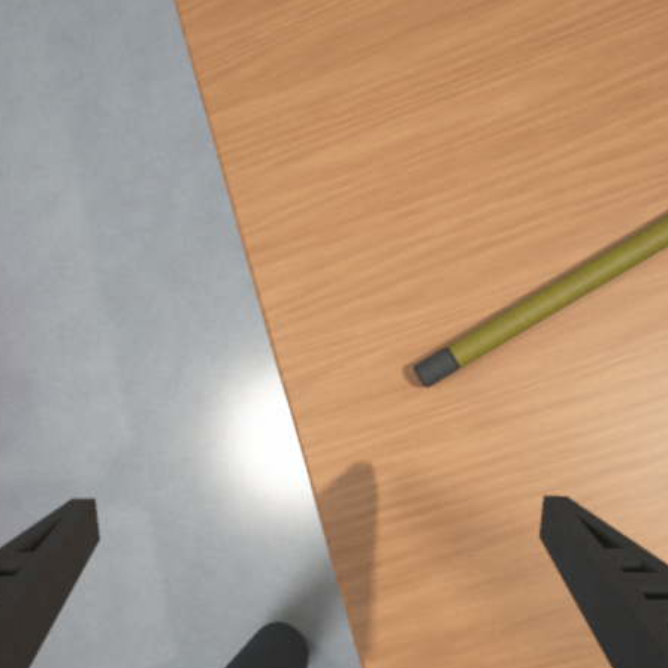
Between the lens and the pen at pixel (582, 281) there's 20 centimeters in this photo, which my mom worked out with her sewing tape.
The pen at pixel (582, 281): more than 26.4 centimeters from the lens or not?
no

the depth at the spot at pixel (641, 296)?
The depth is 20.5 centimeters.

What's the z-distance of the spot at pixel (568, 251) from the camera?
The depth is 21.2 centimeters.

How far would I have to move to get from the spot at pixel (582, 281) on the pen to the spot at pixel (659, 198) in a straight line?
I get 4.7 centimeters.

